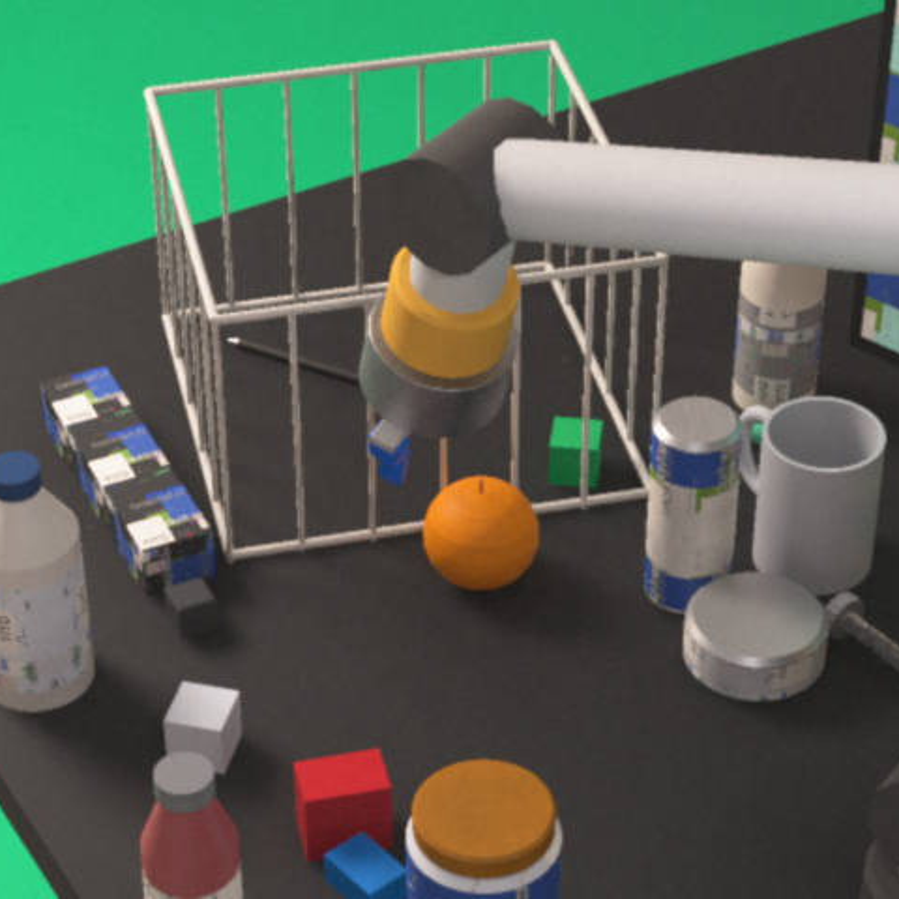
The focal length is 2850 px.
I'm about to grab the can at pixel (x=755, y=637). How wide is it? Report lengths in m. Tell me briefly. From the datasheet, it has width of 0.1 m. 0.1 m
